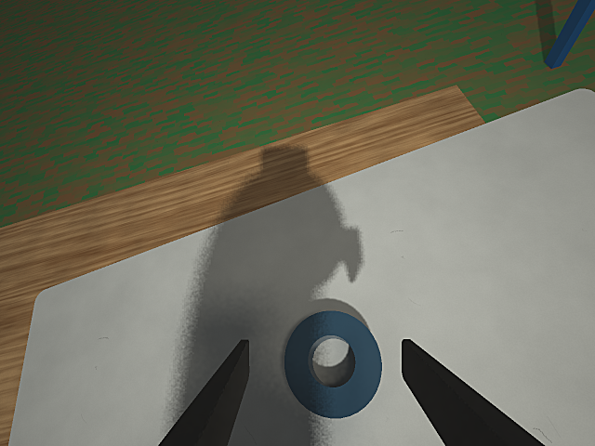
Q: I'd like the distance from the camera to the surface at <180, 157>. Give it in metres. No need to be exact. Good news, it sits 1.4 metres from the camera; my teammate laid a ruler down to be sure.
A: 1.4 metres
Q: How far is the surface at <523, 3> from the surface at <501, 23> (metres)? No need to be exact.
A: 0.18 metres
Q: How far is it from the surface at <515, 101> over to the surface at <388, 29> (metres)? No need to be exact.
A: 0.75 metres
